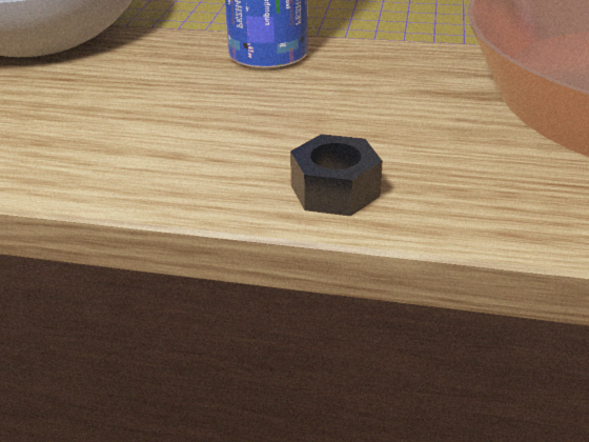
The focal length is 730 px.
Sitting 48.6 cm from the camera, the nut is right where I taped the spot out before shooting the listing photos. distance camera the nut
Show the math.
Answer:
Depth = 48.6 cm (from the question)
There's nothing to calculate: the depth is 48.6 cm.
